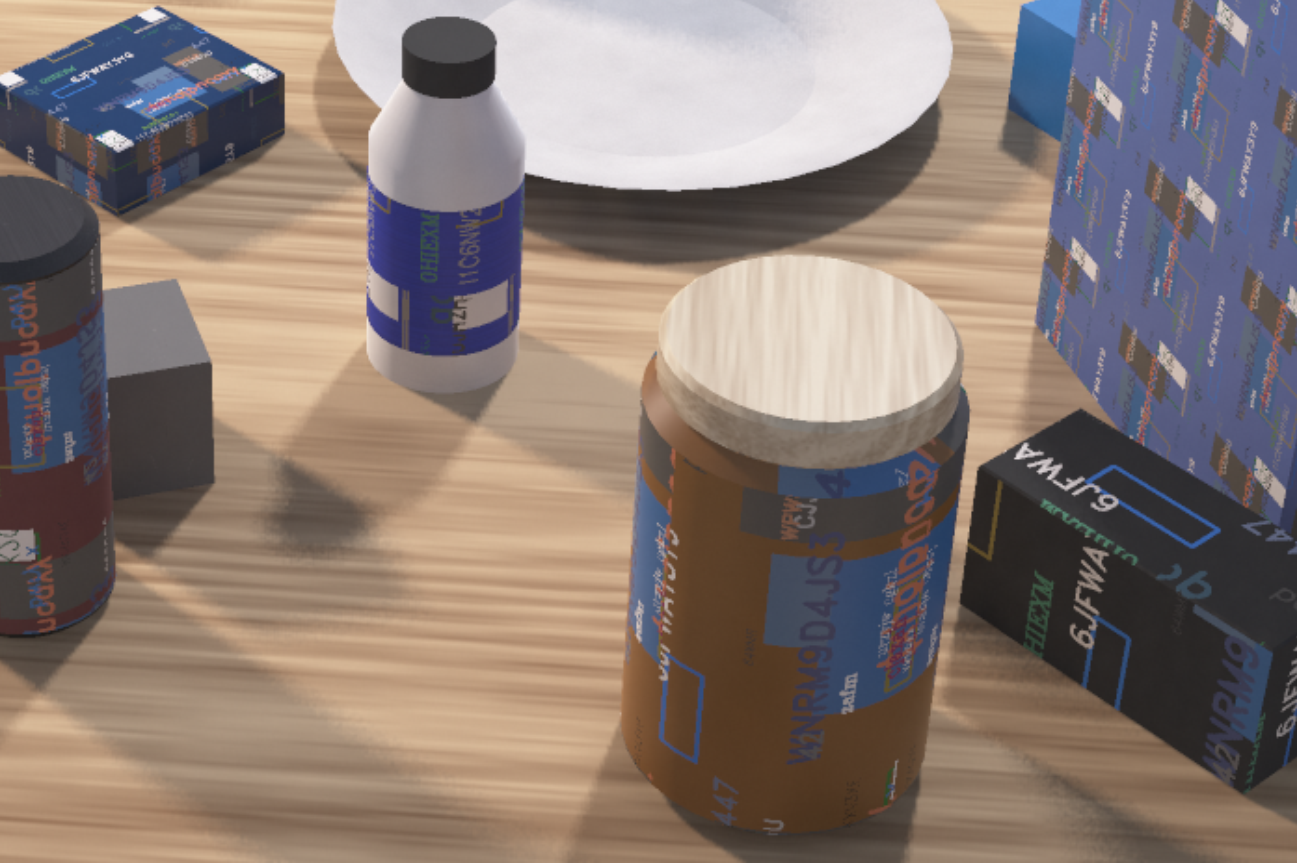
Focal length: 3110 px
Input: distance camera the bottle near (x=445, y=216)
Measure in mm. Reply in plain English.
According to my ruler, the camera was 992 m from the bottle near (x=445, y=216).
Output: 992 m can't be right. It looks like about 992 mm.
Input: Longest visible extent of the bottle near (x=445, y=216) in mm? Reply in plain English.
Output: My estimate is 127 mm.
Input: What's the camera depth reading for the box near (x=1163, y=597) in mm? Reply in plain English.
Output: Roughly 870 mm from the viewpoint.
